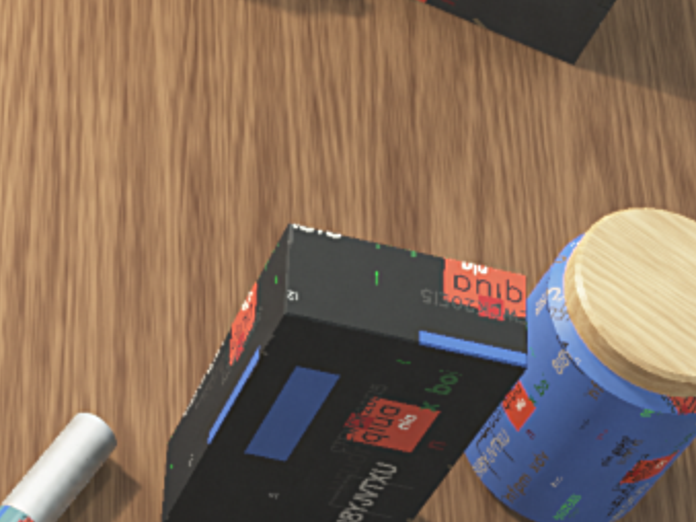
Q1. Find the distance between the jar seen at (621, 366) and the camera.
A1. ~38.4 in

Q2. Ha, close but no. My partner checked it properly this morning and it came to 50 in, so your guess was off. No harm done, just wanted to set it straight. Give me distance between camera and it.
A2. 50 in

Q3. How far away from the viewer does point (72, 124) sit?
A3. ~56.5 in

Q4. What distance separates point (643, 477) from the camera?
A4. ~53.1 in

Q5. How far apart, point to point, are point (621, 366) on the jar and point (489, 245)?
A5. ~9.2 in

